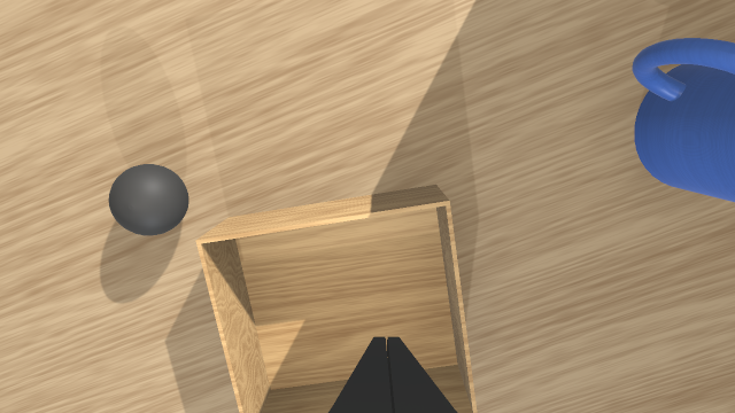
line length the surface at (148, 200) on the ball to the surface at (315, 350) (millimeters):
135
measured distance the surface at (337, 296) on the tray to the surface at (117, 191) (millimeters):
135
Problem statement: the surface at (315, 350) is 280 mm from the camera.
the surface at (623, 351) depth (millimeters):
279
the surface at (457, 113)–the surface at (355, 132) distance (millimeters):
59
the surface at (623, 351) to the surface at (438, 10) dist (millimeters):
236
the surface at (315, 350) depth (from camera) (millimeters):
280
